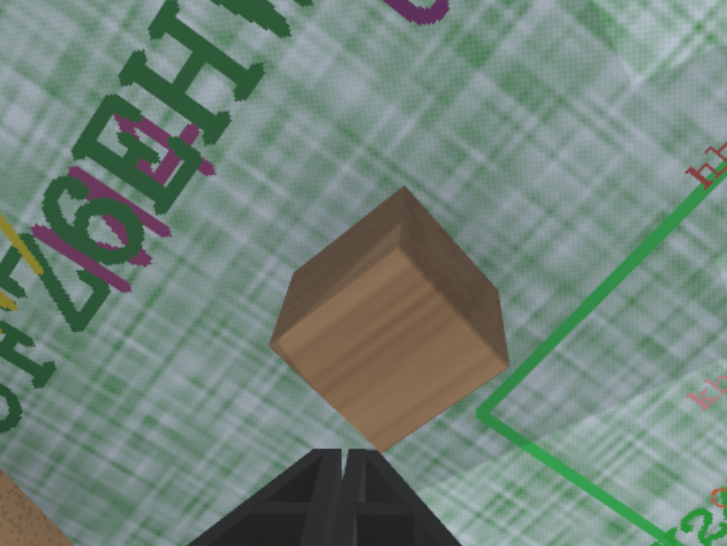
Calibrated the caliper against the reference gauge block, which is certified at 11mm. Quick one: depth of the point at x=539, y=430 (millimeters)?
201
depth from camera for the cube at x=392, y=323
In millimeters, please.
154
